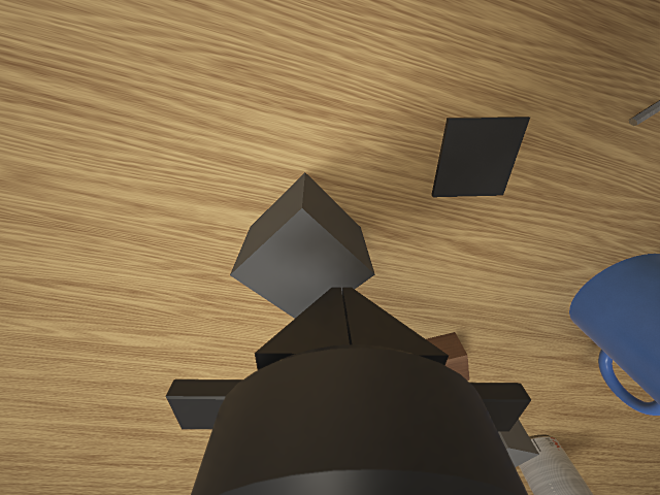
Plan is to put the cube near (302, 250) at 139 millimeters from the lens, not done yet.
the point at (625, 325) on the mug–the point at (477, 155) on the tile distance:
182 millimeters.
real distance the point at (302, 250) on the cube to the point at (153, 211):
119 millimeters.
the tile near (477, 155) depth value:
175 millimeters.
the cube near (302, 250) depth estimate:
144 millimeters.
